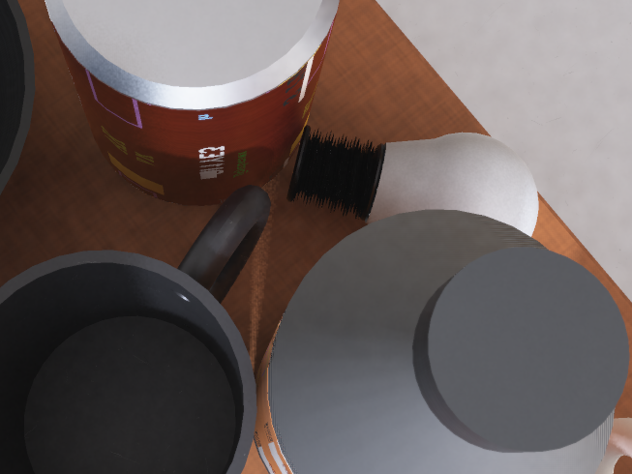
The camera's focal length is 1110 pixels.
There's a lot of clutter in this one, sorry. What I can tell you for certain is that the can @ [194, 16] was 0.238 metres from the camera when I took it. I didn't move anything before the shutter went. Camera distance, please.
0.238 metres

